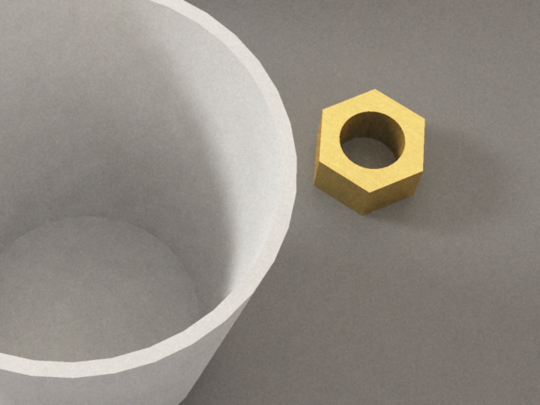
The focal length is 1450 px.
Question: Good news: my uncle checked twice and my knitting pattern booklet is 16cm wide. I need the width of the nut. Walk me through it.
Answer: Distance ≈ 36.1 cm
Edges: (316, 148), (423, 156)
Span in the image = √((423 − 316)² + (156 − 148)²) = 107 px
Real span = distance × span in the image / focal length = 36.1 × 107 / 1450 = 2.7 cm
